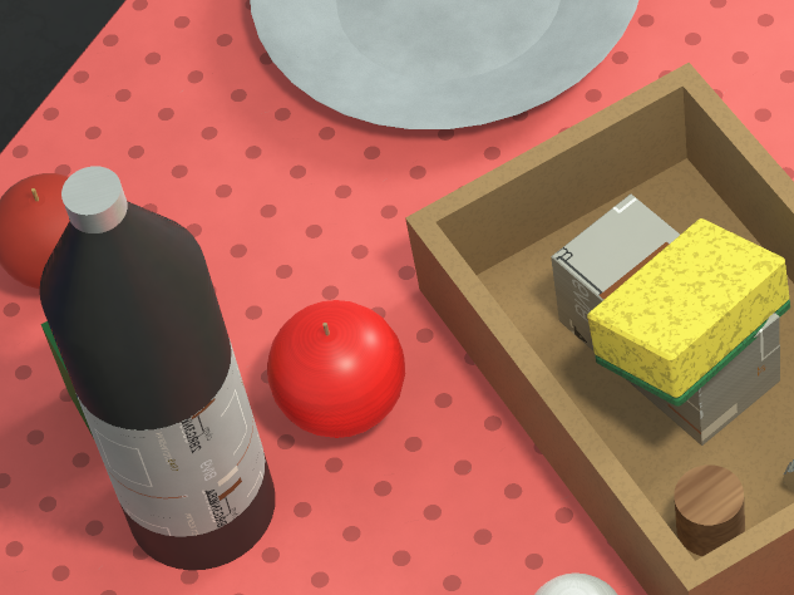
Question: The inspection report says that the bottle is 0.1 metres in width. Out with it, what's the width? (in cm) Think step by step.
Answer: Actual size = 10.0 cm (from the question)
So the width is 10.0 cm.
